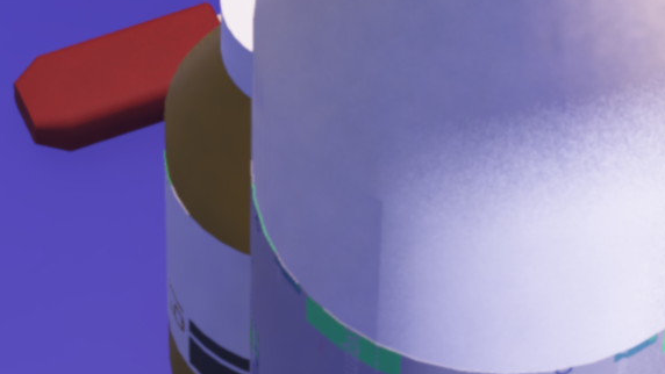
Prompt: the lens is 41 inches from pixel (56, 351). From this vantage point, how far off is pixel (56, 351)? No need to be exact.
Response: 41 inches

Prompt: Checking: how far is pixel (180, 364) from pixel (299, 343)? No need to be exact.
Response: 7 inches

